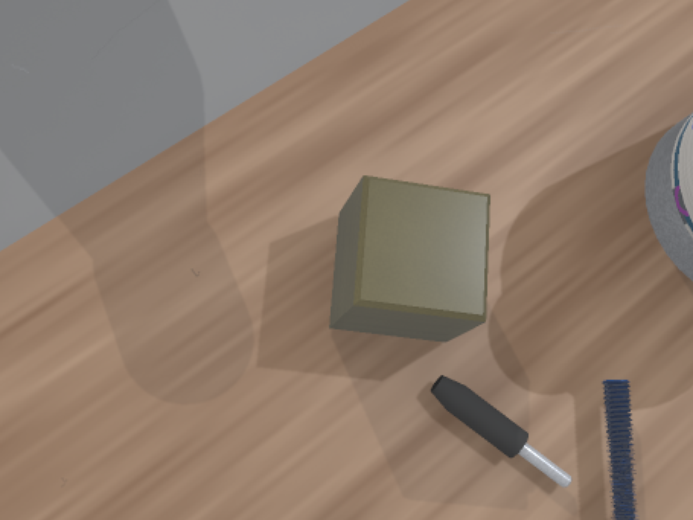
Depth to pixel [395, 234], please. 21.7cm
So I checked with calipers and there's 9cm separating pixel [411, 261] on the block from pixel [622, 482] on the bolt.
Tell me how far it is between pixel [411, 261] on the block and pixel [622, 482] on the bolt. 9cm
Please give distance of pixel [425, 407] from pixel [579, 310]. 5.9cm
